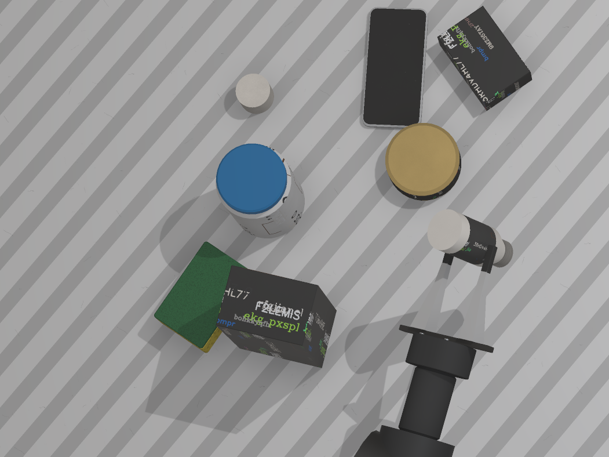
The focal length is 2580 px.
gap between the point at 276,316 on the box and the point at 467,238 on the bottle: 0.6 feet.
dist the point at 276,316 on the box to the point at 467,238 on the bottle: 0.6 feet
